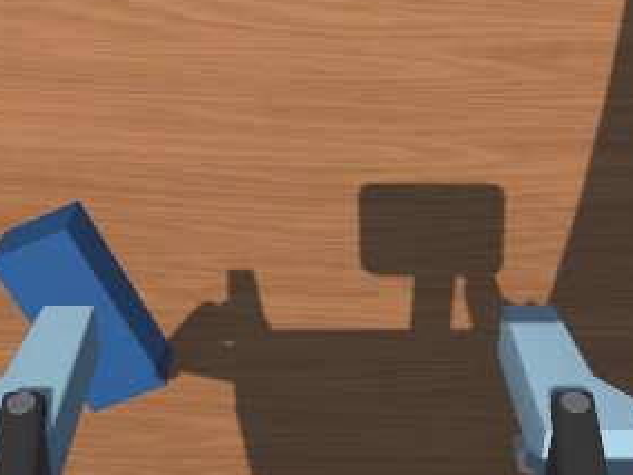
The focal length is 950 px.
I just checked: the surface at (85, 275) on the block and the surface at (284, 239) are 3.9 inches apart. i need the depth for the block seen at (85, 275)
17.8 inches
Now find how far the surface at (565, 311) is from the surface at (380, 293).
3.9 inches
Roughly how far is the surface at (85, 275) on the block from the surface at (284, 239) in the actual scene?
3.9 inches
